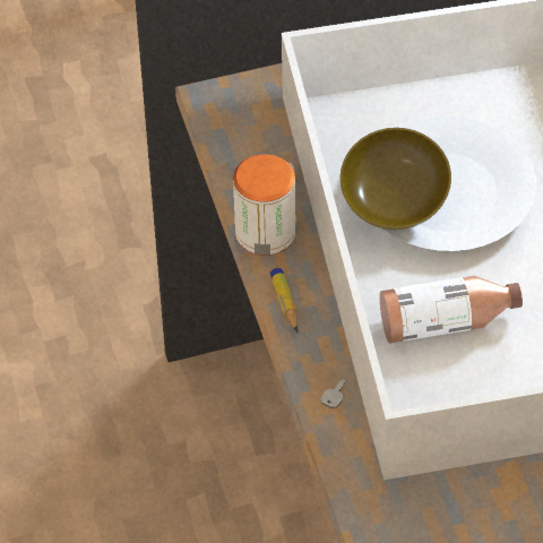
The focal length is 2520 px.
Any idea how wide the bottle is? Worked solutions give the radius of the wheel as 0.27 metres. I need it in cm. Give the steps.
Distance ≈ 296.7 cm
Endpoints: (447, 279), (455, 332)
Size in the image = sqrt((455 - 447)^2 + (332 - 279)^2) = 54 px
Physical size = distance * size in the image / focal length = 296.7 * 54 / 2520 = 6.4 cm
